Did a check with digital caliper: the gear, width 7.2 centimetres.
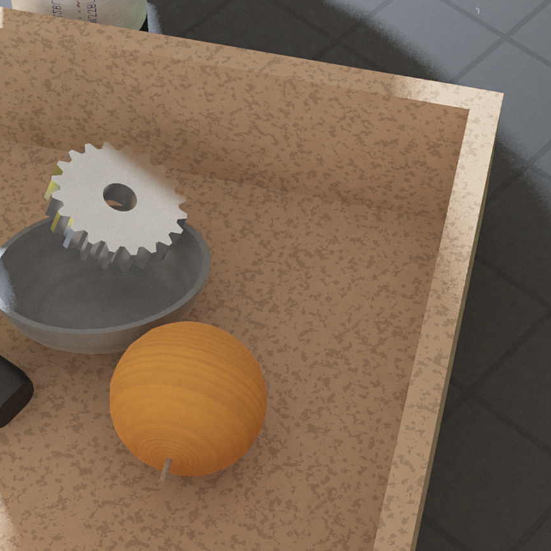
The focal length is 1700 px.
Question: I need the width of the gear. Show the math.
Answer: Actual size ~ 7.2 cm (your figure)
There's nothing to calculate: the width is 7.2 cm.
